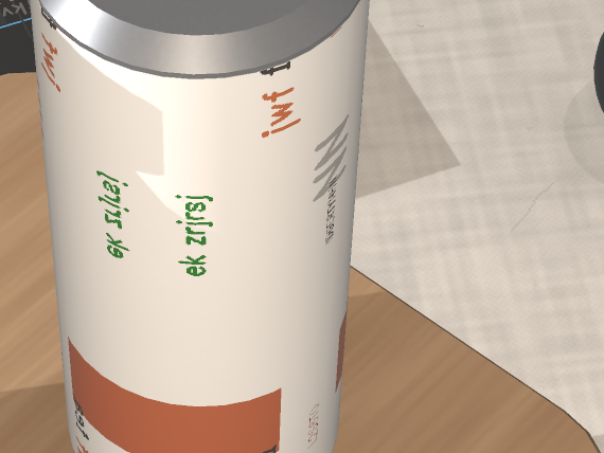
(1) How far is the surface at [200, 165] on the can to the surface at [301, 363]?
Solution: About 6.4 cm.
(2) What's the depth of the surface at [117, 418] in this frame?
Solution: About 41.9 cm.
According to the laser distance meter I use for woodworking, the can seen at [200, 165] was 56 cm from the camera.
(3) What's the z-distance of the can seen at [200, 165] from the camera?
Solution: 56 cm.
